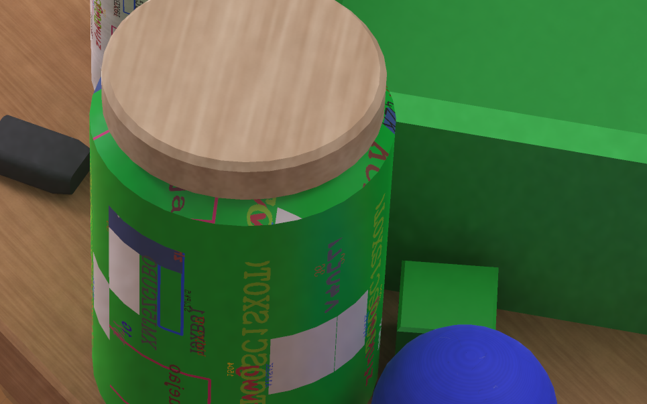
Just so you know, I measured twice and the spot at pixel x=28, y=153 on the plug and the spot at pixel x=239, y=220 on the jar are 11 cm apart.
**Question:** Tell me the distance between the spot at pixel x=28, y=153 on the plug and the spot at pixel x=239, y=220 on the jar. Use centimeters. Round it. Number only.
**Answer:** 11

